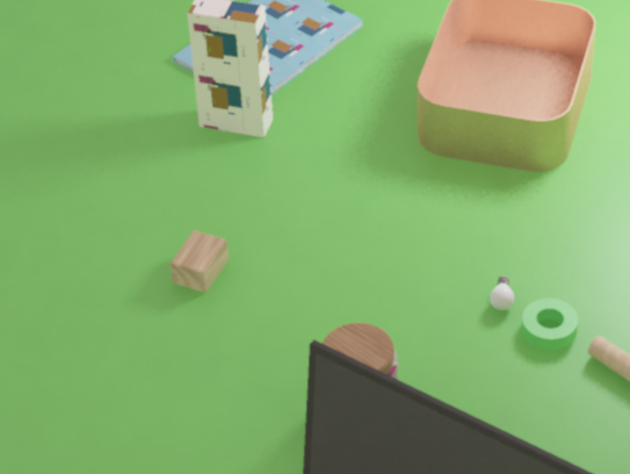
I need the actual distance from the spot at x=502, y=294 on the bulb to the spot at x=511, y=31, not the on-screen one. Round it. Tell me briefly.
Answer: Close to 0.5 m.
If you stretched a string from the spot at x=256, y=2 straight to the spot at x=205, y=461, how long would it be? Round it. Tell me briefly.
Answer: About 0.8 m, straight-line.
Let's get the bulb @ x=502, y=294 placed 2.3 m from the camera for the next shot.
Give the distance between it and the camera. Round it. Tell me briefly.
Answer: It's about 2.2 m away.
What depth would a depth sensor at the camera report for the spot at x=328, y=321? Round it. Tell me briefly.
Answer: I'd say 2.2 m.
